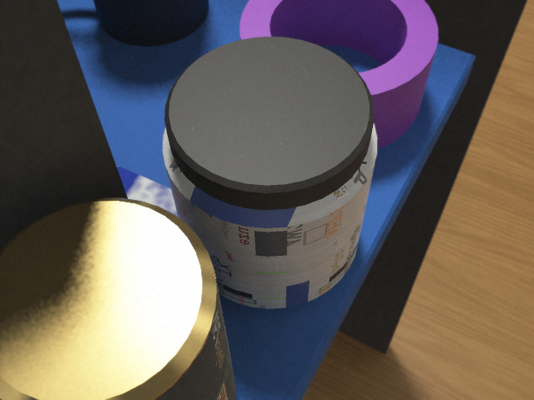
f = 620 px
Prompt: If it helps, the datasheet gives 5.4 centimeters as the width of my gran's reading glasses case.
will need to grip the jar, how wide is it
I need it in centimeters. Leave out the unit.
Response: 8.2

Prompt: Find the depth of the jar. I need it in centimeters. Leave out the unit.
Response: 22.4

